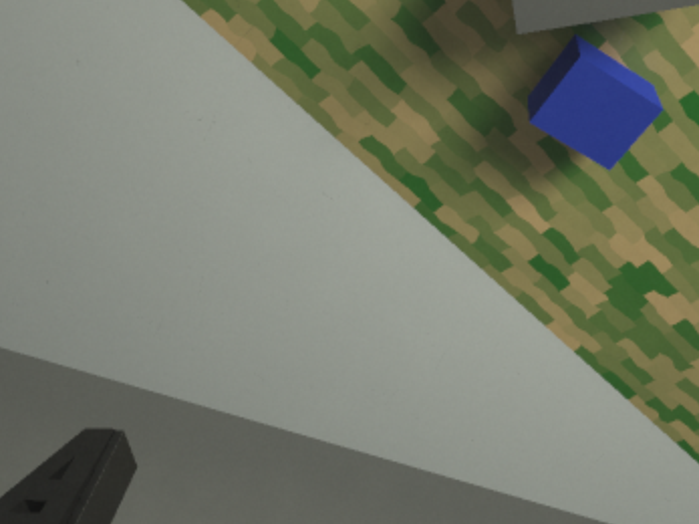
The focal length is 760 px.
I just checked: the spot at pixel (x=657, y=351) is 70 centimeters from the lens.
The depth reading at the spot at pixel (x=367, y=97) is 58.5 centimeters.
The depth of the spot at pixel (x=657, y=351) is 70 centimeters.
